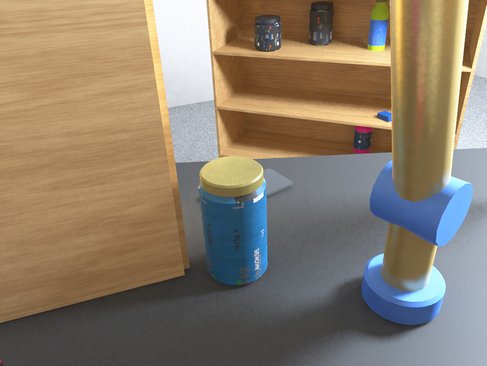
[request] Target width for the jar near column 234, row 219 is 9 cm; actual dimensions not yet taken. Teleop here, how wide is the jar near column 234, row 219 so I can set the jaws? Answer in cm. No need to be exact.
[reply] 8 cm
